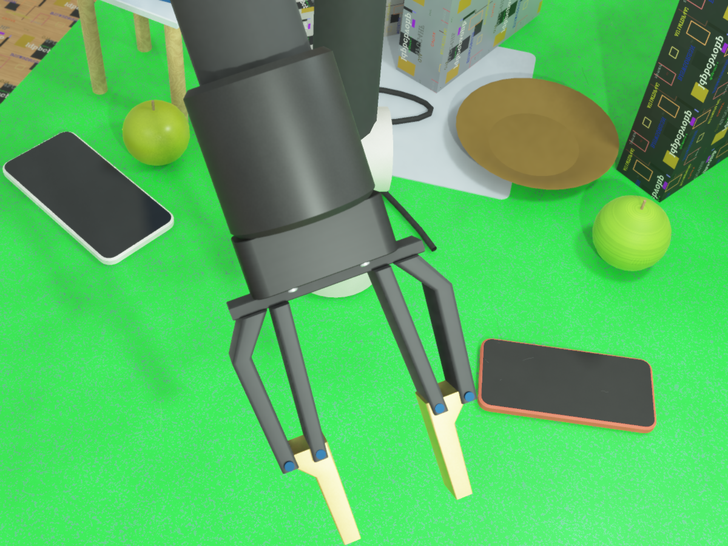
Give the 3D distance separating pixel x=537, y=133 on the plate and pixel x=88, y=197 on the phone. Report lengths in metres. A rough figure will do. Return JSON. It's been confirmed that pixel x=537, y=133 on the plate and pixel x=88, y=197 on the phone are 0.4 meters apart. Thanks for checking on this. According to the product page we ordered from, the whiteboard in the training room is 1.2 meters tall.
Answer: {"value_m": 0.4}
